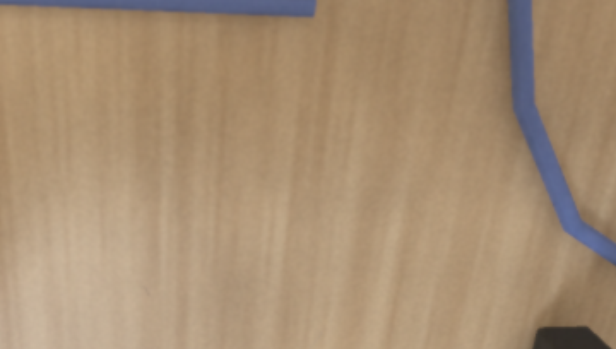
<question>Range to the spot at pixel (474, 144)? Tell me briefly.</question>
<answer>Maybe 4.8 inches.</answer>
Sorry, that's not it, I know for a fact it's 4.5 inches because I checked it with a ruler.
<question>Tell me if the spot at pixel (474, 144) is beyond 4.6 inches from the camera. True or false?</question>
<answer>False</answer>
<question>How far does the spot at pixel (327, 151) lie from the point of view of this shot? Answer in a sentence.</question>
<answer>That's 4.3 inches.</answer>
